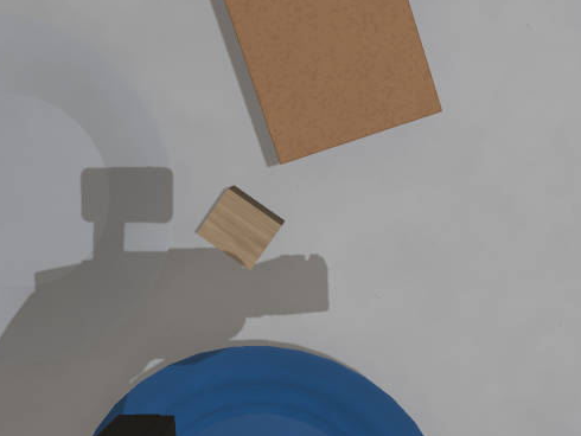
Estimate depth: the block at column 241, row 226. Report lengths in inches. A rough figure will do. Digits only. 14
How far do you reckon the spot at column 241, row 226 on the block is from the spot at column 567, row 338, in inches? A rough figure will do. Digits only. 8
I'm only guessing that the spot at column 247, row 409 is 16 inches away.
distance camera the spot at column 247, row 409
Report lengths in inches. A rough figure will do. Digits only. 15
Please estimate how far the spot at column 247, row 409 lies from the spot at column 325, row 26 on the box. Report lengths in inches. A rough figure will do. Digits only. 9
